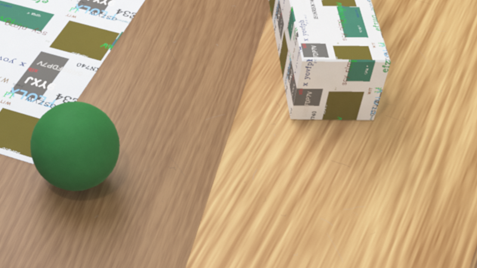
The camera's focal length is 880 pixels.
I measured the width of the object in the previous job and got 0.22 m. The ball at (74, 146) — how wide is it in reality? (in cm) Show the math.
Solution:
Depth ≈ 41.0 cm
Edge pixels: (30, 146), (119, 146)
Span in pixels = 119 − 30 = 89 px
True span = depth × span in pixels ÷ focal length = 41.0 × 89 ÷ 880 = 4.1 cm
